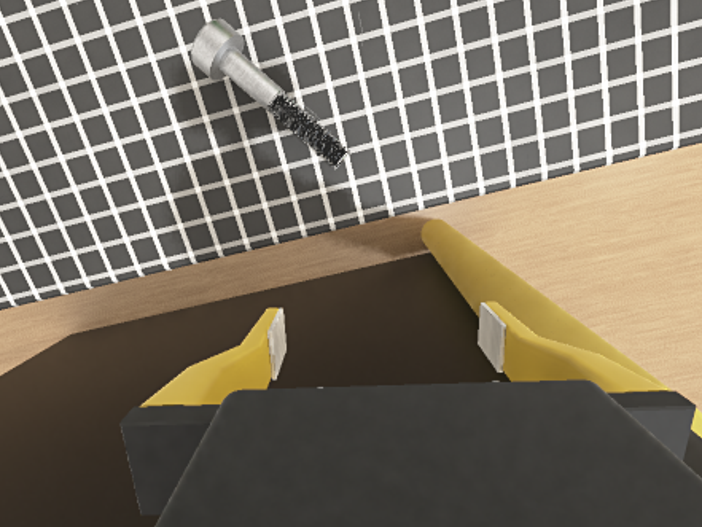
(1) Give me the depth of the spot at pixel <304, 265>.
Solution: Roughly 119.1 cm
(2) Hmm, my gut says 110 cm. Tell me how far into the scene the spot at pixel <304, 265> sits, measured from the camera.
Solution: Roughly 119.1 cm
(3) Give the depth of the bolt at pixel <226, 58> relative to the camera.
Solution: Roughly 21.9 cm
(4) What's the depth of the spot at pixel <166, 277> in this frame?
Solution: Roughly 121.8 cm
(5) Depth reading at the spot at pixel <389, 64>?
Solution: Roughly 23.7 cm
